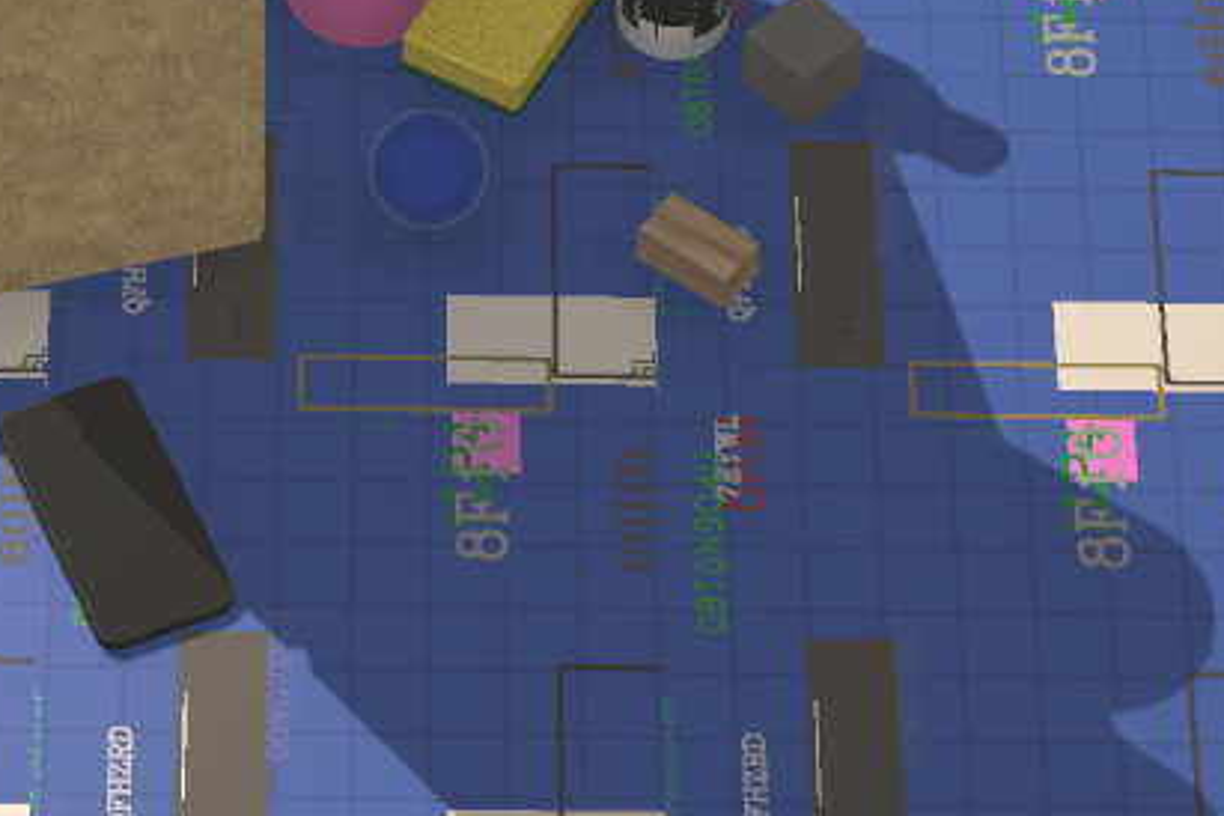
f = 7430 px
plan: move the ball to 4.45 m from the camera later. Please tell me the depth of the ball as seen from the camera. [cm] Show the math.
Actual size ≈ 5.6 cm
Edges: (370, 169), (486, 169)
Apparent size = 486 - 370 = 116 px
Distance from the camera = focal length · actual size / apparent size = 7430 · 5.6 / 116 = 358.7 cm
